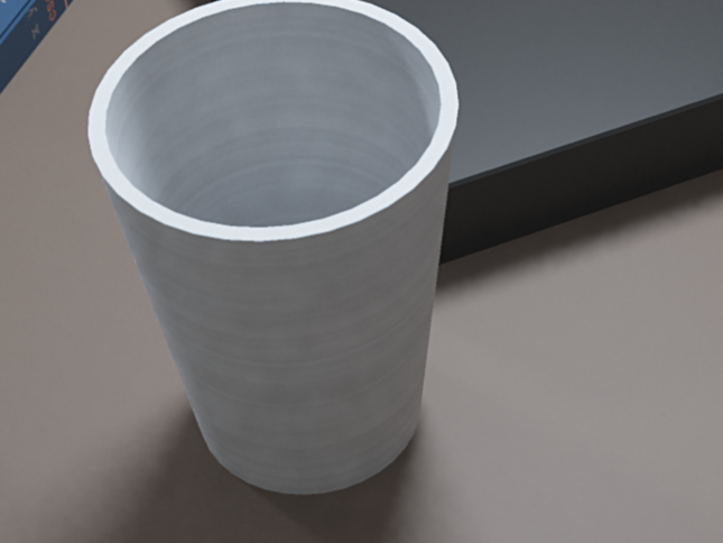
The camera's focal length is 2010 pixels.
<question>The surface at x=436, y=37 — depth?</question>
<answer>Around 46.7 centimeters.</answer>
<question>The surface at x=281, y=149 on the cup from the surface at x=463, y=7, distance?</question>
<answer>Around 8.7 centimeters.</answer>
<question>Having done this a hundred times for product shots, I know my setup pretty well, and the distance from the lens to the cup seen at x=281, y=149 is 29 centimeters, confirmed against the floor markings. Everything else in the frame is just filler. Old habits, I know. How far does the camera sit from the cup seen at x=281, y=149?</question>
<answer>29 centimeters.</answer>
